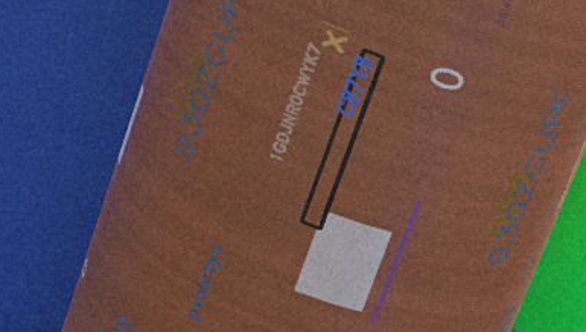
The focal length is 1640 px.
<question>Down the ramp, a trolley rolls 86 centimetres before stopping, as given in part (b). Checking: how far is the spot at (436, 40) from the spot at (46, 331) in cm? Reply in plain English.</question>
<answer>I get 11.4 centimeters.</answer>
